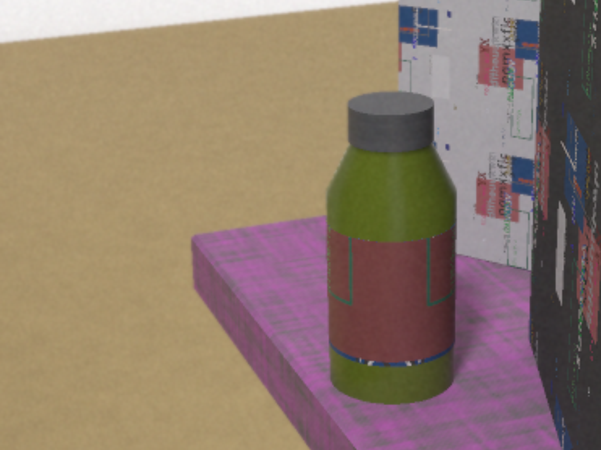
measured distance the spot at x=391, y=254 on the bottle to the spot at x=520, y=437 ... 3 inches
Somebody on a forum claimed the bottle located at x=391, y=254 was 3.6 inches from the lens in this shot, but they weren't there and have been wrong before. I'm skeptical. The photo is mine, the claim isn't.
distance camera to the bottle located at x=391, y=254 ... 19.2 inches
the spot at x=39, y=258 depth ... 113 inches
